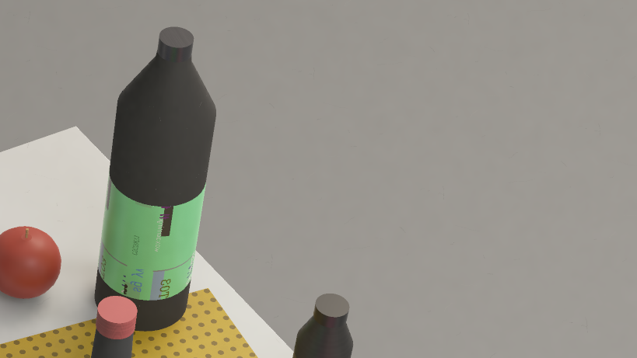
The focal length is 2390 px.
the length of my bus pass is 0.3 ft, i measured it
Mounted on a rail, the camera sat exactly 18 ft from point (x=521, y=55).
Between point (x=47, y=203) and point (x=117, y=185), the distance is 1 ft.
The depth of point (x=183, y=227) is 9.6 ft.
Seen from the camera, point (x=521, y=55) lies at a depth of 18 ft.
